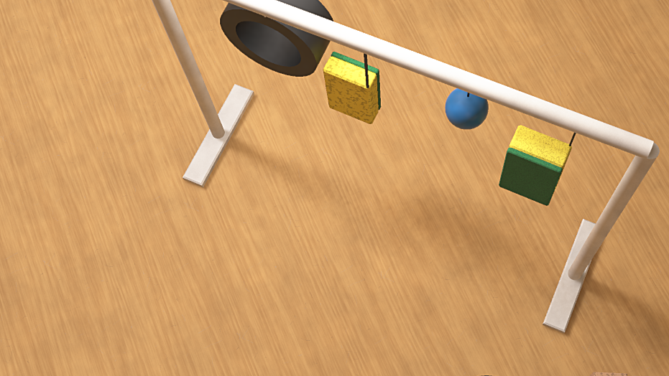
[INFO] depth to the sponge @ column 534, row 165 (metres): 0.876
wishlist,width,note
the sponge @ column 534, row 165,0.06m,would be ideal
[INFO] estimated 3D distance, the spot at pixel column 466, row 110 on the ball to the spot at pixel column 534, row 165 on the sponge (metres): 0.087
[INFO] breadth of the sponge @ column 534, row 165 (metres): 0.057
